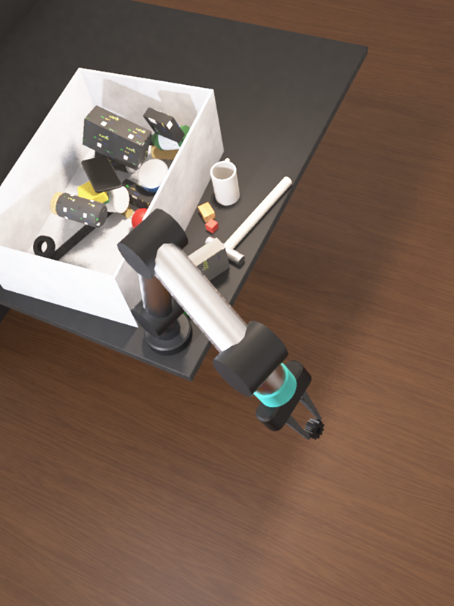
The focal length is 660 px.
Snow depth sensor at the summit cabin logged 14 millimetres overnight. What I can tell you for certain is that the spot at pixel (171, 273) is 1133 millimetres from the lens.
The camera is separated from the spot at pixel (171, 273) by 1133 millimetres.
